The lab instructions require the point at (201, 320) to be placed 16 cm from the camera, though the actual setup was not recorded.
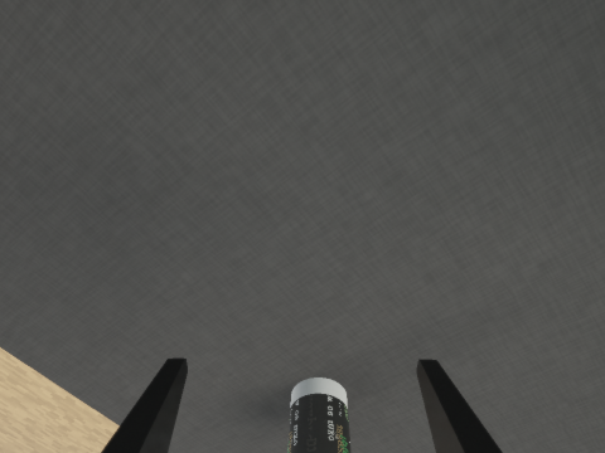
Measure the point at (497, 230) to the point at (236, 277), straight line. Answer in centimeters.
17.2
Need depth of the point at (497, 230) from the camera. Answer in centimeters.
24.6
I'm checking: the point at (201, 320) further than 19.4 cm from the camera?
Yes.
